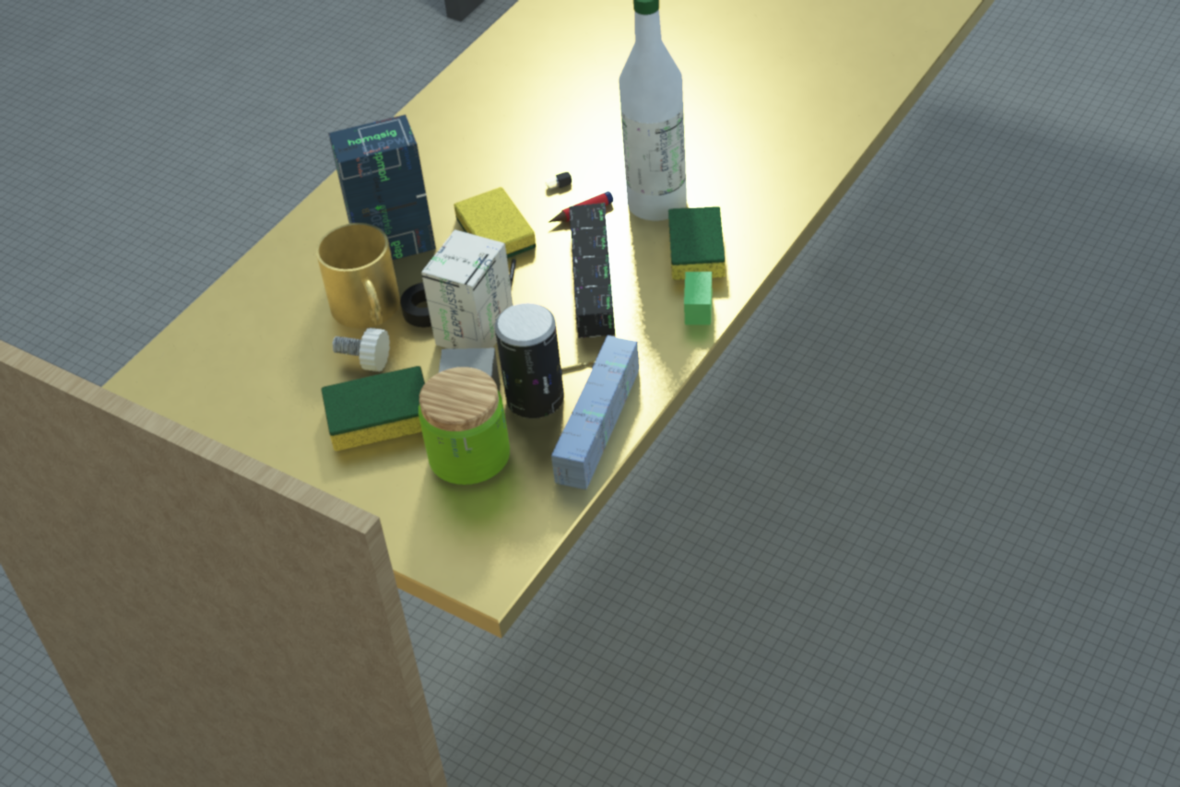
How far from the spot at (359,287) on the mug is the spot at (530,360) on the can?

The distance is about 26 cm.

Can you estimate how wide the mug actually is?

That'd be about 8 cm.

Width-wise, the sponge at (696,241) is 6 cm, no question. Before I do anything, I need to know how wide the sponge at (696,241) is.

Using the given value, 6 cm.

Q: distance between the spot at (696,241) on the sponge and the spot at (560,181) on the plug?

Straight line: 22 cm.

